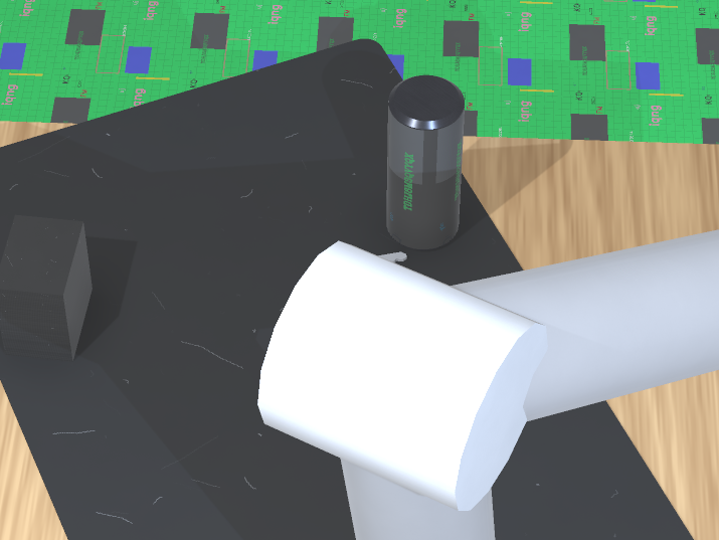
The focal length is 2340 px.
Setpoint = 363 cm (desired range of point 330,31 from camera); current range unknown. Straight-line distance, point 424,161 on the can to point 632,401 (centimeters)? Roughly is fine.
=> Around 22 cm.
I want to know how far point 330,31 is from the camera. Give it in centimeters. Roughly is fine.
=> Around 311 cm.
